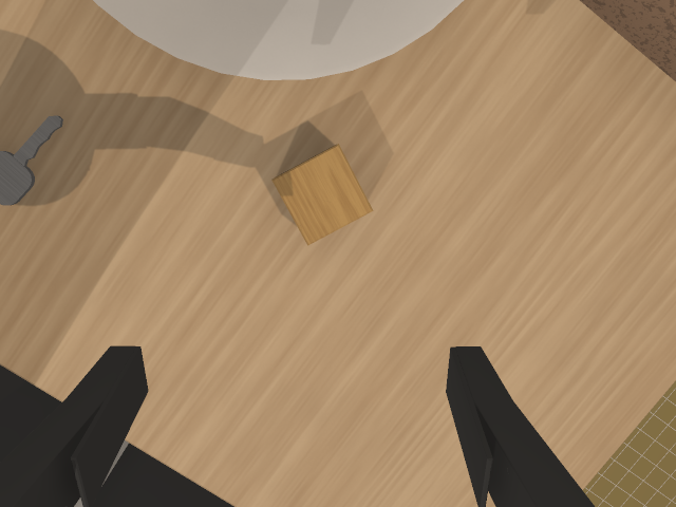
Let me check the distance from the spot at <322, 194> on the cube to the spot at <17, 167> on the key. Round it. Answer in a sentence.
The distance is about 15cm.
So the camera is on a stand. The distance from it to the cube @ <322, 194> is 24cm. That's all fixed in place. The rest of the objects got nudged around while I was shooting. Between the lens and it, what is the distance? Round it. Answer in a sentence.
You said it's 24cm.
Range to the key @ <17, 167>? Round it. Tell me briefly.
26cm.
